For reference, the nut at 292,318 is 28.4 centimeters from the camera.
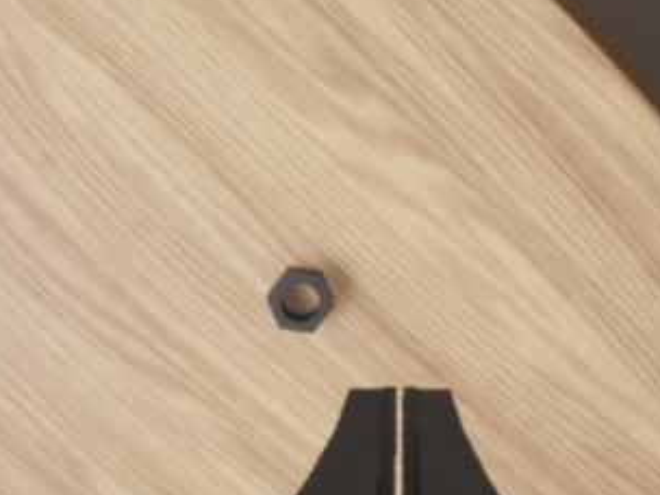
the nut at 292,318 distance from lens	28.4 centimeters
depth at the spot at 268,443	30.4 centimeters
